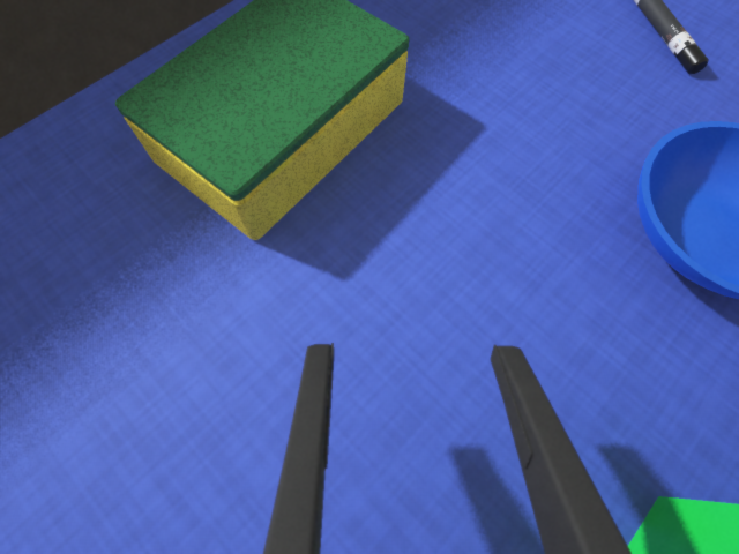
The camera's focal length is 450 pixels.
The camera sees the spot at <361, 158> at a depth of 0.209 meters.
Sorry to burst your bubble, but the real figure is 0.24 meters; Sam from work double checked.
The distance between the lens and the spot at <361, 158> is 0.24 meters.
